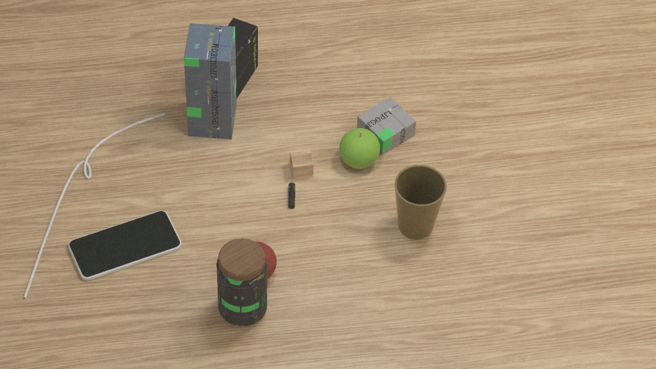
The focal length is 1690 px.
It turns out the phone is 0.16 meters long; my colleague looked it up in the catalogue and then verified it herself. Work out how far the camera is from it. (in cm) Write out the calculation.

Actual span: about 16.0 cm (as stated)
Endpoints: (74, 262), (174, 228)
Apparent span = sqrt((174 - 74)^2 + (262 - 228)^2) = 106 px
Distance from the camera = focal length * actual span / apparent span = 1690 * 16.0 / 106 = 255.1 cm
